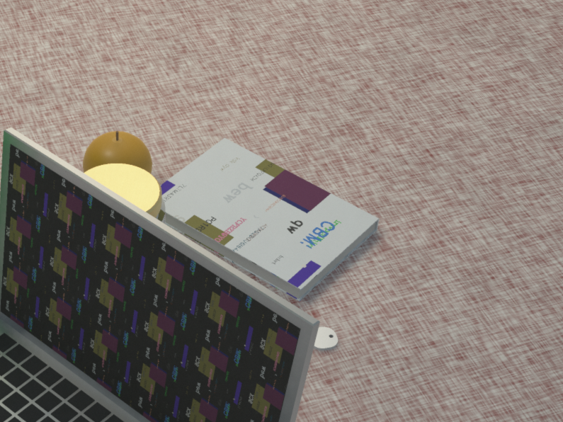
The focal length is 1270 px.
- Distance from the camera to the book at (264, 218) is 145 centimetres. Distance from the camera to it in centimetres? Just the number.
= 145
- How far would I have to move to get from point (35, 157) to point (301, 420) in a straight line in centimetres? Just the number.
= 36.6
